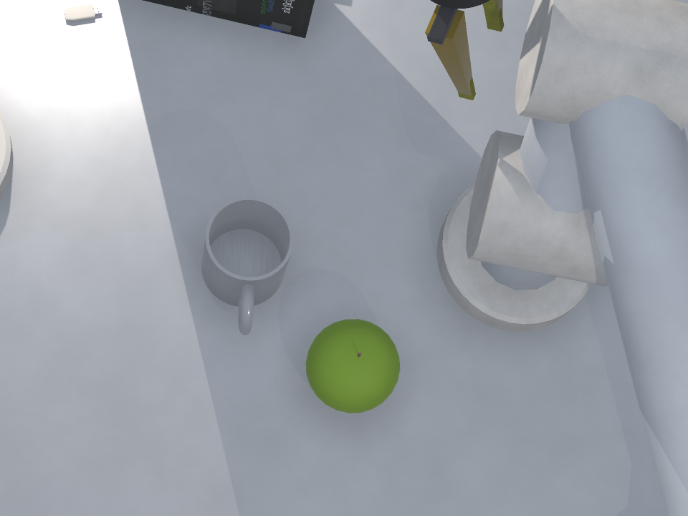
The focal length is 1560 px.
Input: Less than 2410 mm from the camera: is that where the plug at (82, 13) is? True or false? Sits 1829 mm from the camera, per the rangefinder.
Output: true
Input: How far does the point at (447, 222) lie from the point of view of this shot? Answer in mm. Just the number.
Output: 1774
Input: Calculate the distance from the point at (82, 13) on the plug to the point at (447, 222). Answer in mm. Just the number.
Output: 495
